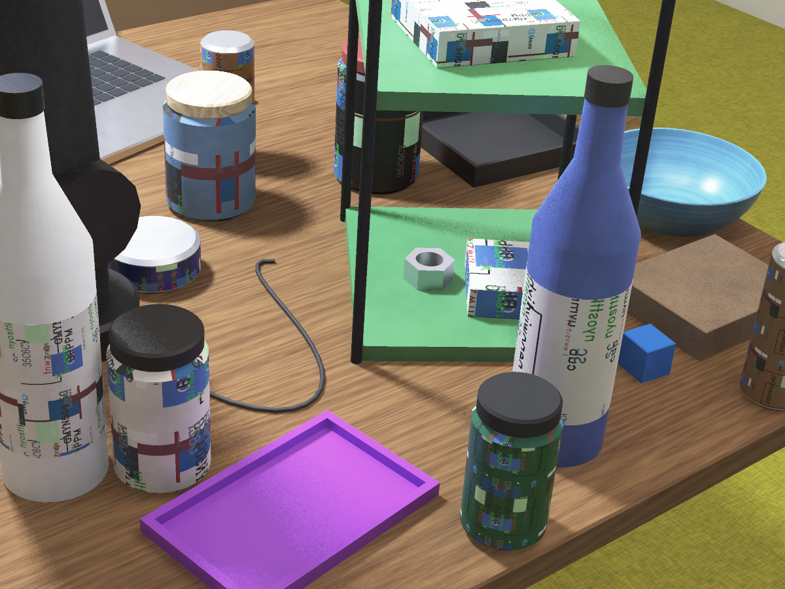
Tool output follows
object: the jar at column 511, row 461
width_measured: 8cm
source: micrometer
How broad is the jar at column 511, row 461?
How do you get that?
Actual size = 8.0 cm (given)
So the width is 8.0 cm.
